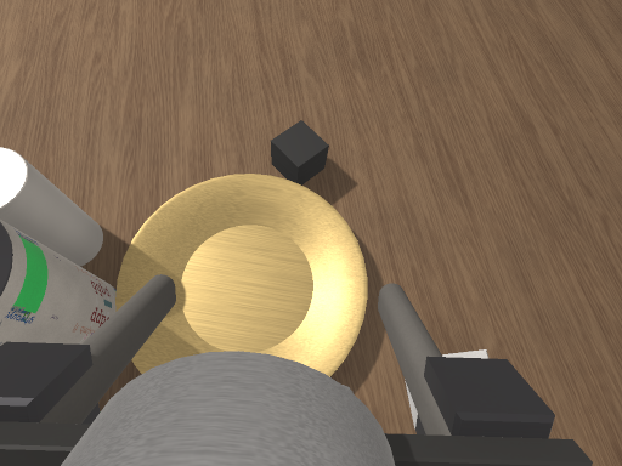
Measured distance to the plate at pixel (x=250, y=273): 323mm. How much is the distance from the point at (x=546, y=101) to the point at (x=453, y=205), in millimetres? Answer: about 217mm
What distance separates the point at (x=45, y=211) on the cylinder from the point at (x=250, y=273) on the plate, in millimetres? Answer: about 161mm
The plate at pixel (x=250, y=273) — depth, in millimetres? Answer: 323mm
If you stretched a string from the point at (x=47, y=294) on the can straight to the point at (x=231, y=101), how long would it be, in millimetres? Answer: about 287mm
